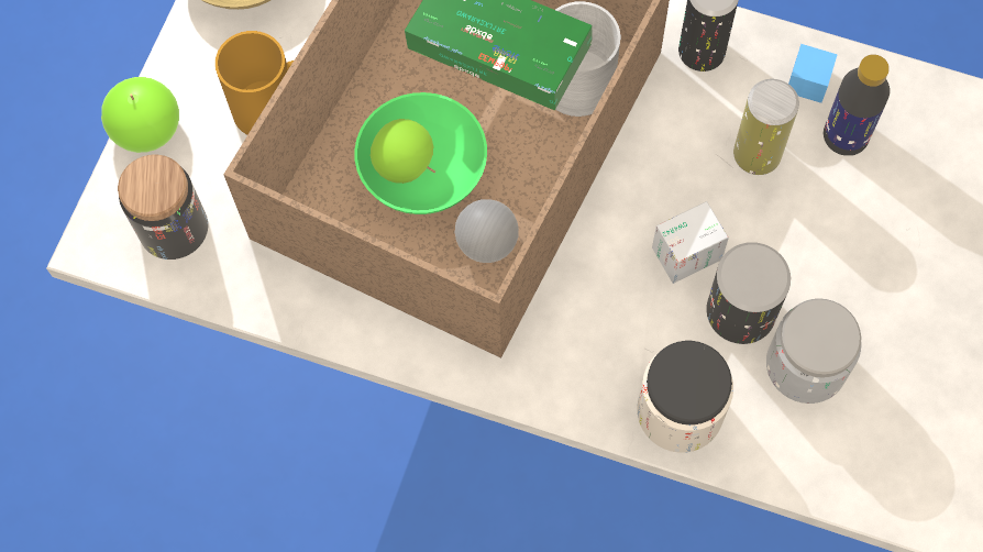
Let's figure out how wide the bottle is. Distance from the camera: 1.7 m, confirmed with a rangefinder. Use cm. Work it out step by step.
Depth: about 170.0 cm, as given
Edges: (836, 95), (881, 113)
Span in pixels = sqrt((881 - 836)^2 + (113 - 95)^2) = 48 px
Focal length: about 1680 px
Physical span = depth * span in pixels / focal length = 170.0 * 48 / 1680 = 4.9 cm
